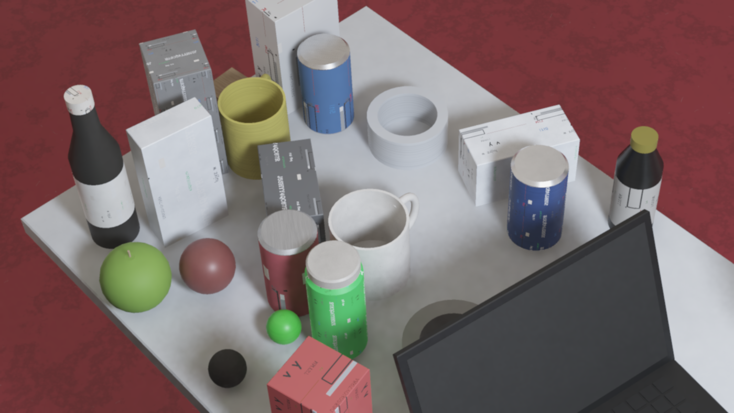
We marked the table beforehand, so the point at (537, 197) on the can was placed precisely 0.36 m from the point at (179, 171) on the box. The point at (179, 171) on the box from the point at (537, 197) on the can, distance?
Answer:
Taking depth into account, the point at (179, 171) on the box and the point at (537, 197) on the can are 0.36 m apart.
